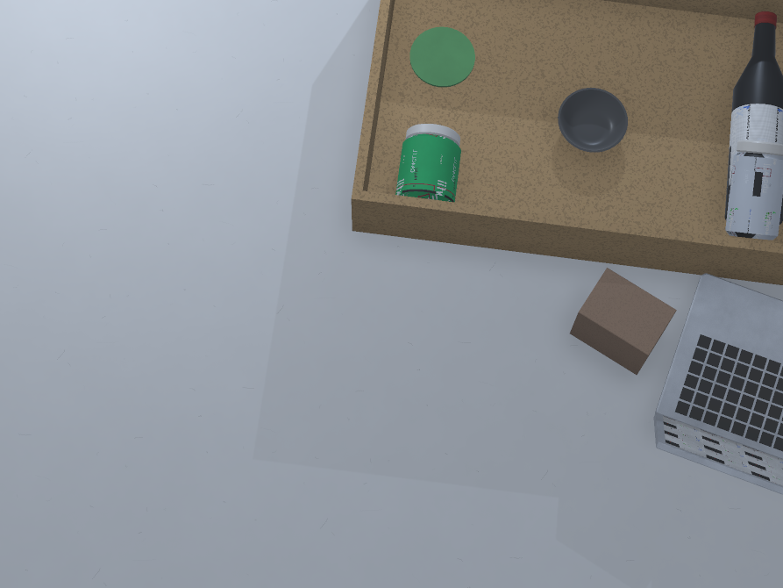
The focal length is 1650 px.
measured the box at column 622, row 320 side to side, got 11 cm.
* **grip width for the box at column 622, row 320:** 11 cm
